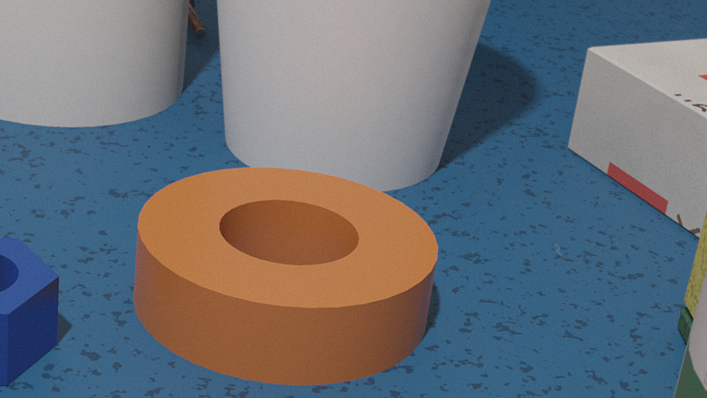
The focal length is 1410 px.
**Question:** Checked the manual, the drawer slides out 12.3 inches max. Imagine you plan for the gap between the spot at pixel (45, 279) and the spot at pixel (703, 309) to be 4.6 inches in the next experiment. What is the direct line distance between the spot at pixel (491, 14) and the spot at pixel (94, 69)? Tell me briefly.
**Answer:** The distance is about 7.9 inches.

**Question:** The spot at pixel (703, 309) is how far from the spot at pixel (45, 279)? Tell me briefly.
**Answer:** I'd say 5.5 inches.

